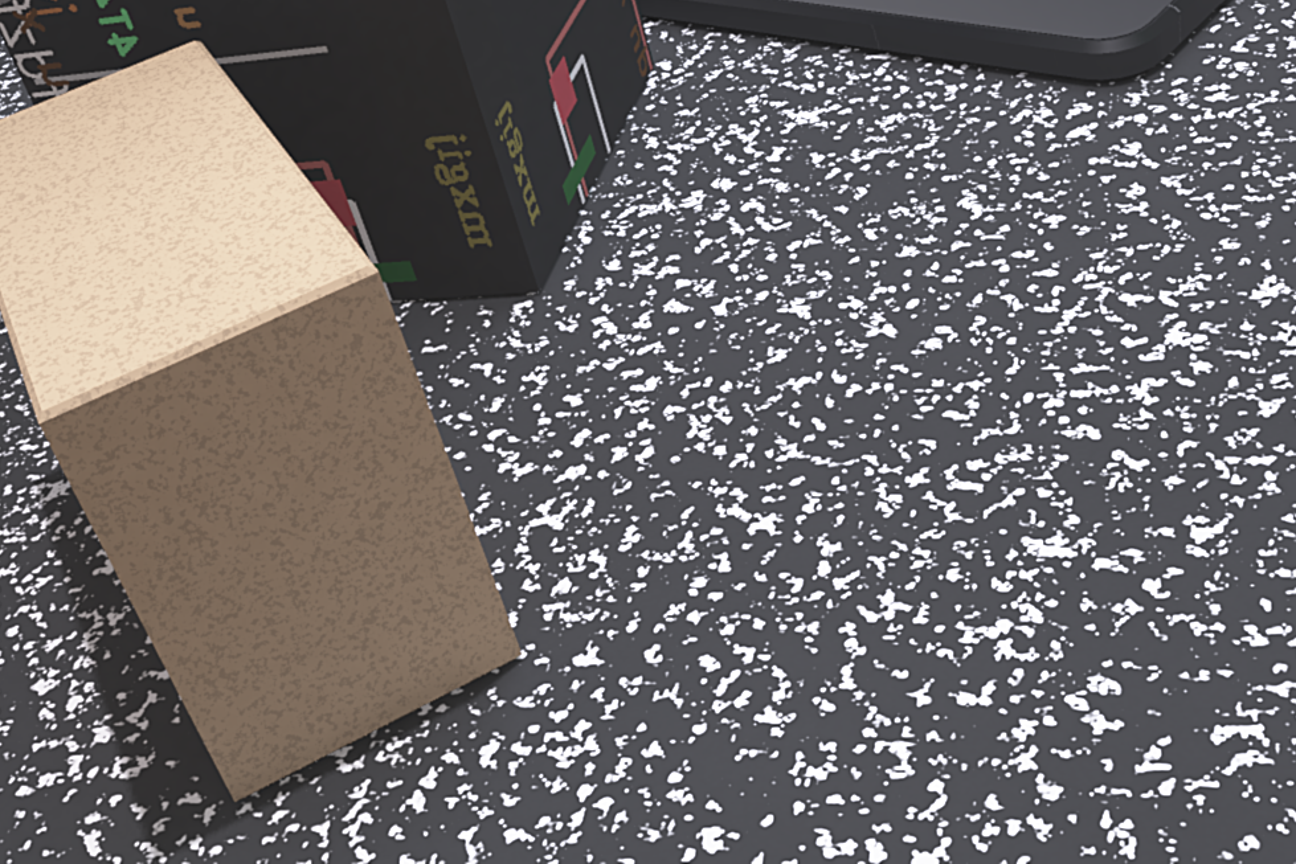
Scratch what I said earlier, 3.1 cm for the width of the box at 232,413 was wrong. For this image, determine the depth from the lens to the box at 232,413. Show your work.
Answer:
Physical size ≈ 3.8 cm
Edges: (70, 482), (394, 316)
Size in the image = √((394 − 70)² + (482 − 316)²) = 364 px
Focal length ≈ 1860 px
Distance from the camera = focal length × physical size ÷ size in the image = 1860 × 3.8 ÷ 364 = 19.4 cm
